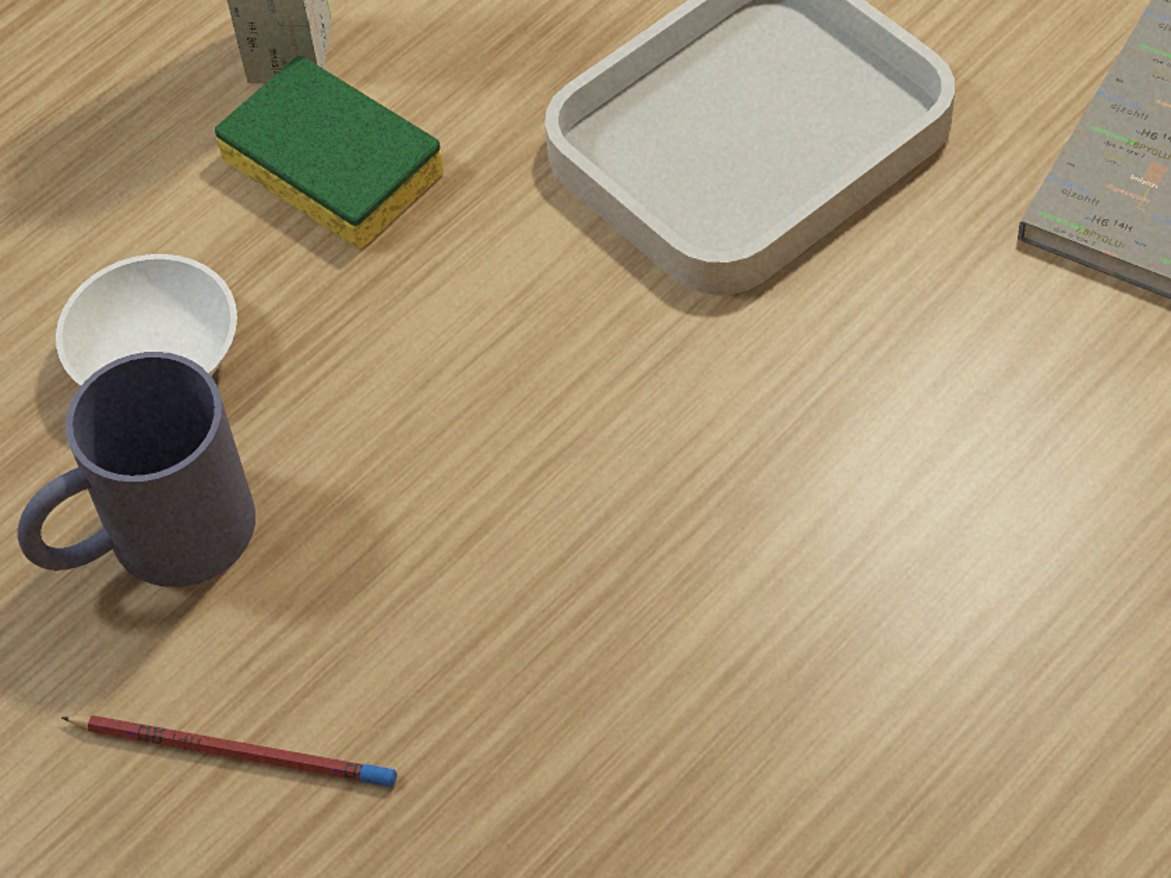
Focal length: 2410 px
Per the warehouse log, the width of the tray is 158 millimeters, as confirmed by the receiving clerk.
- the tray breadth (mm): 158
